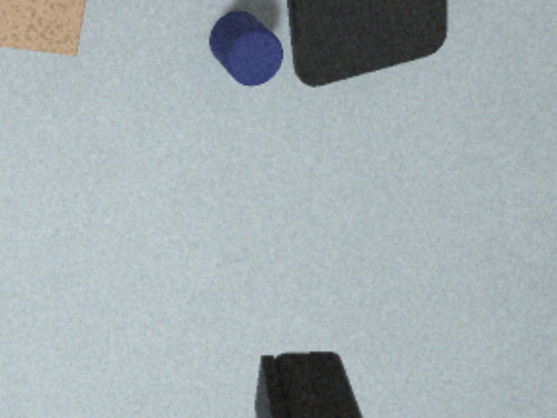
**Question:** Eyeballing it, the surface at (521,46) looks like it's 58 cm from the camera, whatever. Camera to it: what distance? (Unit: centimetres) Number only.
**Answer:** 48.9

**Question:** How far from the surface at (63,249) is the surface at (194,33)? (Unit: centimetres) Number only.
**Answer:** 12.5

